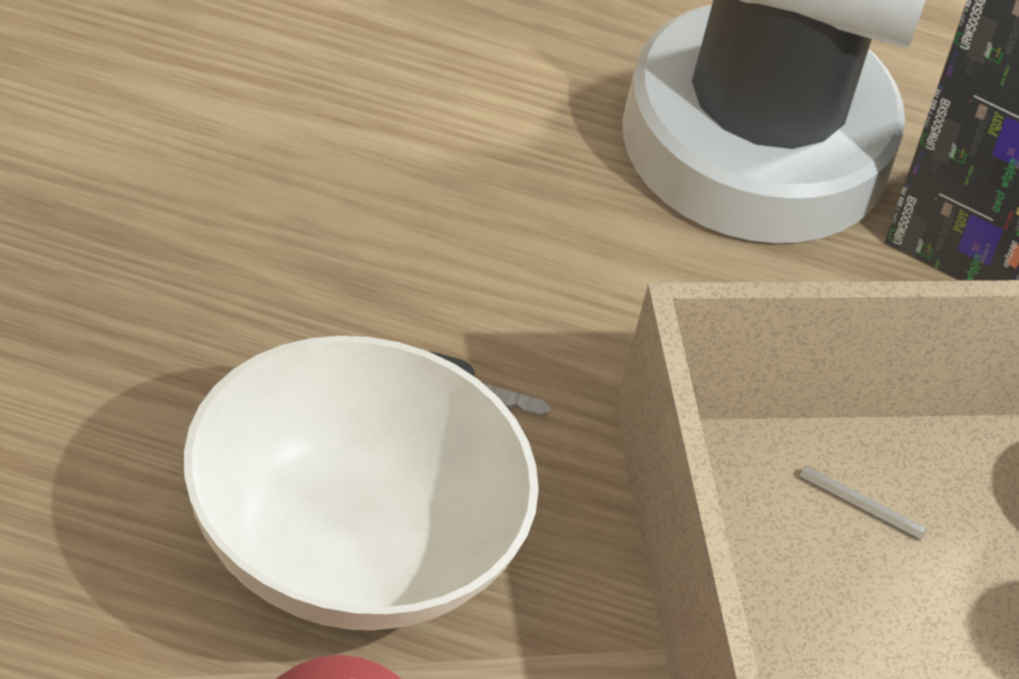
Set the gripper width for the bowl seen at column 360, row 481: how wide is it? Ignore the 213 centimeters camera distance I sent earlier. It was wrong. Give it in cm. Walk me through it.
Depth ≈ 128.3 cm
Edges: (201, 403), (511, 558)
Apparent span = √((511 − 201)² + (558 − 403)²) = 347 px
Focal length ≈ 3500 px
Real span = depth × apparent span / focal length = 128.3 × 347 / 3500 = 12.7 cm
